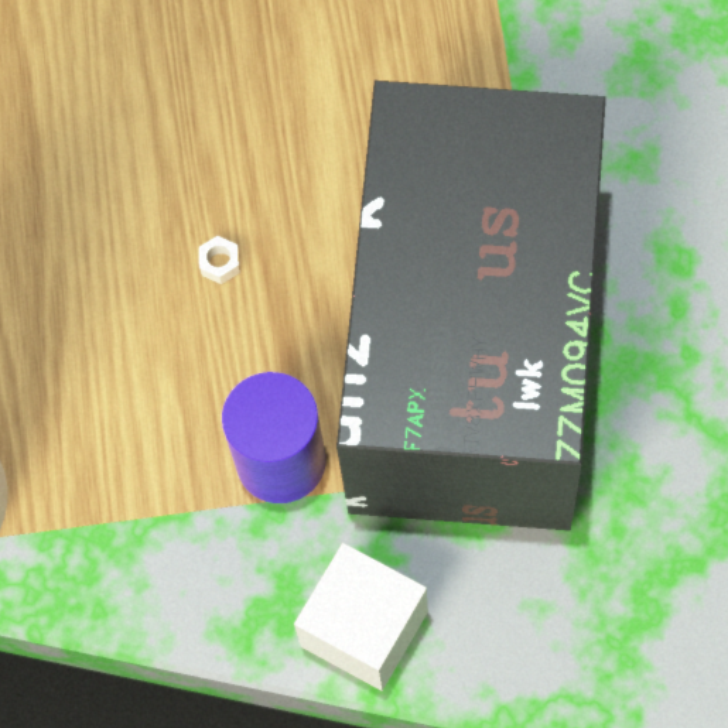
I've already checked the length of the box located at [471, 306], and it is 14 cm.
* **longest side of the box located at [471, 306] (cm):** 14
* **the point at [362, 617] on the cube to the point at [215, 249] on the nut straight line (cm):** 15.1
